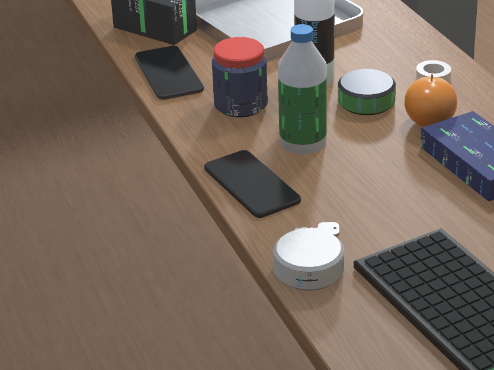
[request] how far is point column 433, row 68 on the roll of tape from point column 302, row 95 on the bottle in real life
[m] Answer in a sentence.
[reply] It comes to 0.31 meters.
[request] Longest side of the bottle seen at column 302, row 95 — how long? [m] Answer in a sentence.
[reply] That's around 0.18 meters.
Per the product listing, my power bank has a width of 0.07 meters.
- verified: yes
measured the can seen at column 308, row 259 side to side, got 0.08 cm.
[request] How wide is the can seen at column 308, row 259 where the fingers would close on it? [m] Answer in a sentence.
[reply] About 0.08 meters, going by the photo. Is 0.08 cm a typo?
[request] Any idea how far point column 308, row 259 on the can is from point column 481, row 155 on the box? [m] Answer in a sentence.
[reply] It's about 0.32 meters.
